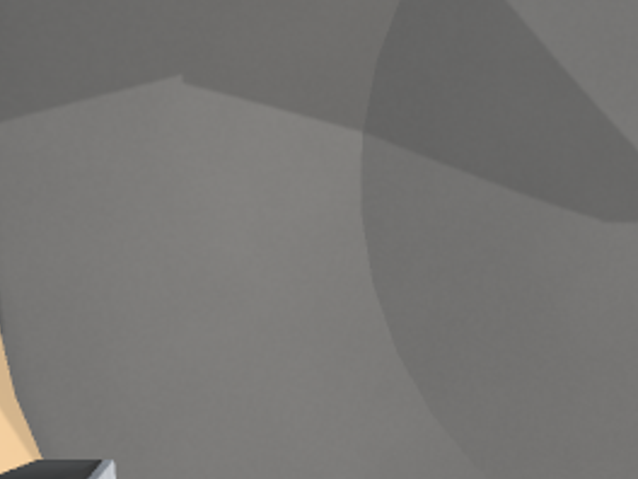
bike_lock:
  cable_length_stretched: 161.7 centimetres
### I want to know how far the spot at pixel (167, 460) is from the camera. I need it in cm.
16.2 centimetres.

